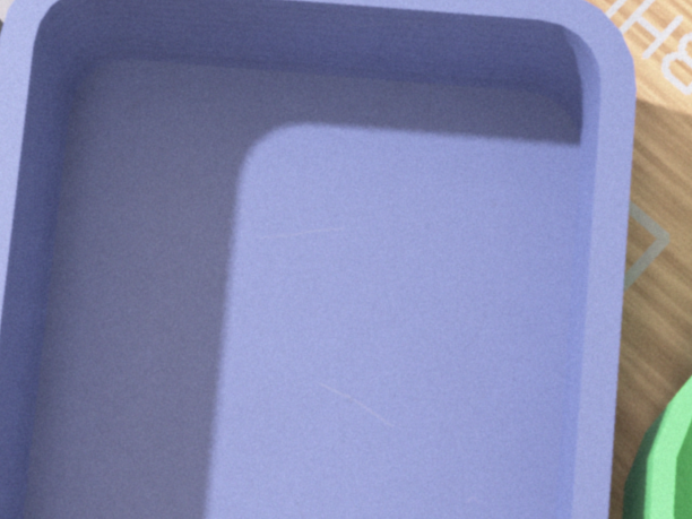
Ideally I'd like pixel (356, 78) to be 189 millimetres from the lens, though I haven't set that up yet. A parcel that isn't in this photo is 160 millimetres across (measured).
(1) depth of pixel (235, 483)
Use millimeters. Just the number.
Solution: 413
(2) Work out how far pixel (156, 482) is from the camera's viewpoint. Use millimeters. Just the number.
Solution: 413
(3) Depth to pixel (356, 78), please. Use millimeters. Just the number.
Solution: 429
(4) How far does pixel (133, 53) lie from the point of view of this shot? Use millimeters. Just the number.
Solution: 427
